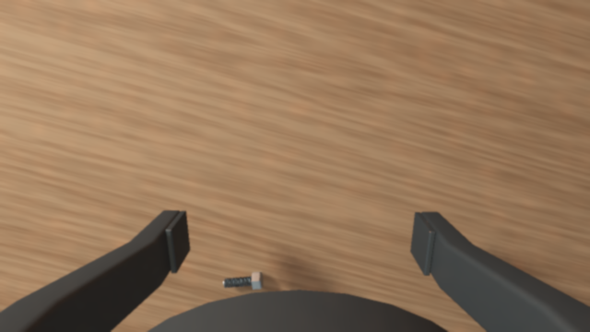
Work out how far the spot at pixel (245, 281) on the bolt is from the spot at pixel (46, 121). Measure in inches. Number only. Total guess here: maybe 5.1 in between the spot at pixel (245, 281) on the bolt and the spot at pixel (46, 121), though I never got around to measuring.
5.7
